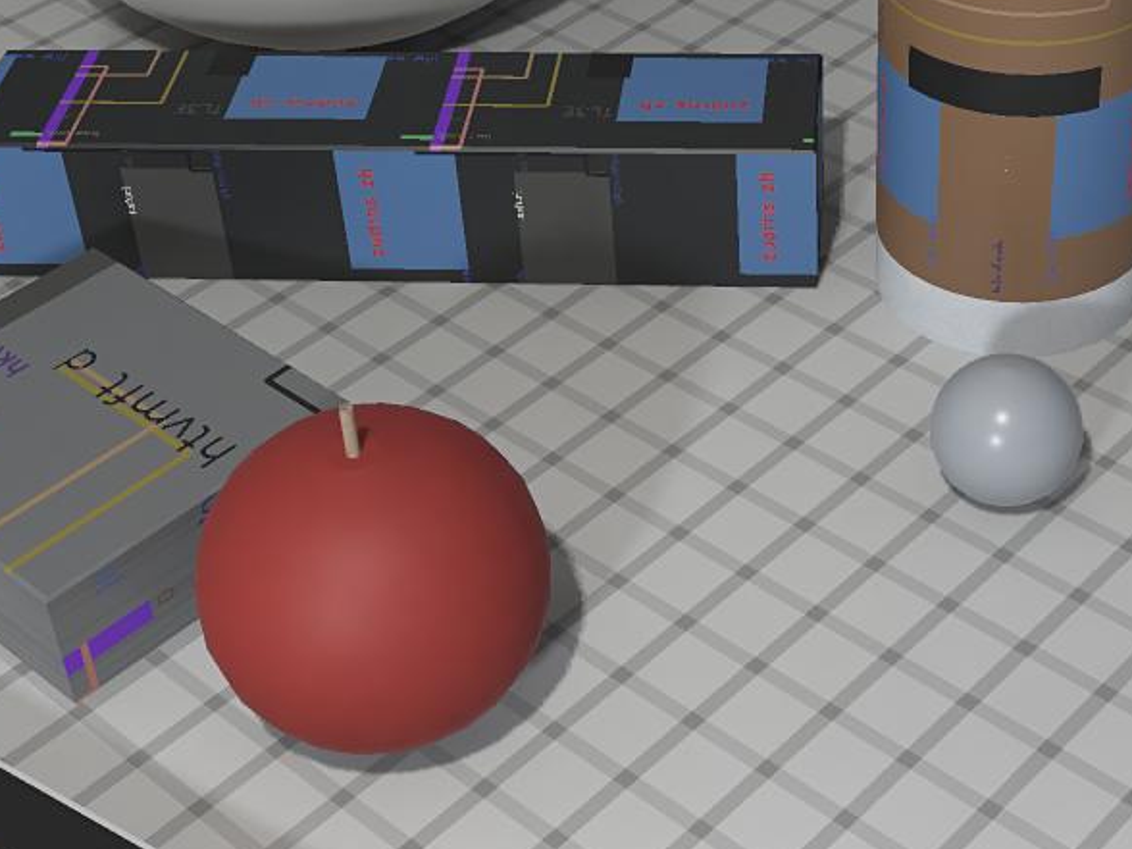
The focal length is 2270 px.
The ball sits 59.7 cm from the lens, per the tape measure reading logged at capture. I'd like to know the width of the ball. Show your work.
Distance = 59.7 cm (your figure)
Opposite edges: (952, 375), (1060, 483)
Size in the image = sqrt((1060 - 952)^2 + (483 - 375)^2) = 153 px
Real size = distance * size in the image / focal length = 59.7 * 153 / 2270 = 4.0 cm
